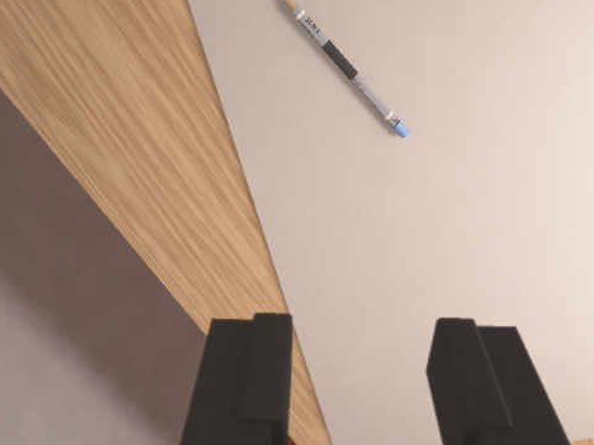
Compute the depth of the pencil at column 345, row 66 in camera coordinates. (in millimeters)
I'd say 334 millimeters.
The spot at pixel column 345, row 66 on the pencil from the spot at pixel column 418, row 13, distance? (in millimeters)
About 56 millimeters.
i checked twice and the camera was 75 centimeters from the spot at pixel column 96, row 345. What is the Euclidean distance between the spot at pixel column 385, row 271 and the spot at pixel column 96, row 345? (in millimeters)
Straight line: 507 millimeters.
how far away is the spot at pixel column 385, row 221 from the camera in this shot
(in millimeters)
The depth is 397 millimeters.
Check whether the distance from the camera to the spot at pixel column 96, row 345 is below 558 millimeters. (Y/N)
N.
